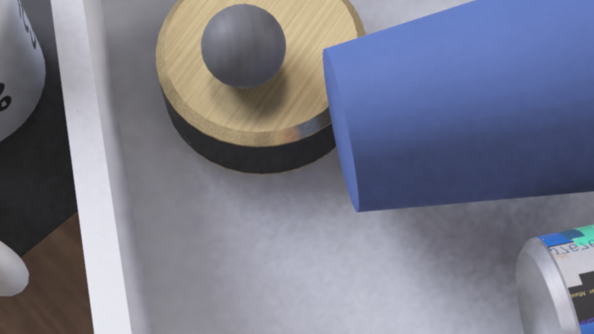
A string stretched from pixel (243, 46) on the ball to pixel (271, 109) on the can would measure 3 cm.
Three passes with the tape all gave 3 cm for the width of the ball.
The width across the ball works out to 3 cm.
